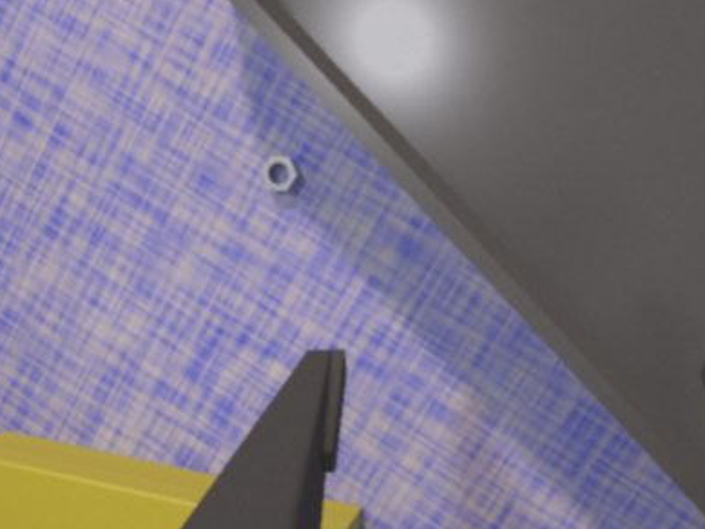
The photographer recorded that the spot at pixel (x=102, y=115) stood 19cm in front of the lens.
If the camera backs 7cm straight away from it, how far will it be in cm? 26cm
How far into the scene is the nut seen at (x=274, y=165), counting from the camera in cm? Roughly 17.7cm
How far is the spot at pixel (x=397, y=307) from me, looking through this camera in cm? Roughly 17.3cm
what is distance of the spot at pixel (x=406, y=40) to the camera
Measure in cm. Roughly 16.6cm
